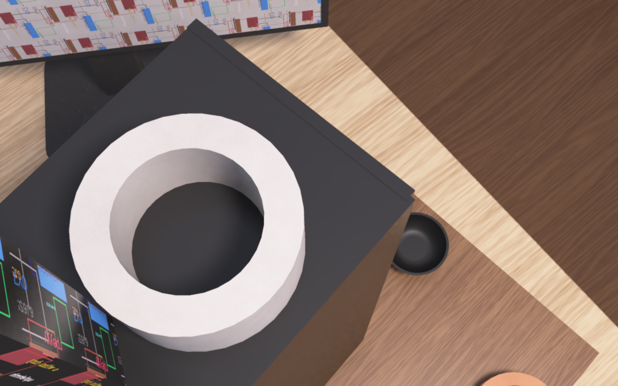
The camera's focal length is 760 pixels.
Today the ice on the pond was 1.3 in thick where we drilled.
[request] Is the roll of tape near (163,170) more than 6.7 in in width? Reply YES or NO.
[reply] NO.
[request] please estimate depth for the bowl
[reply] The distance from the camera to the bowl is 36.4 in.
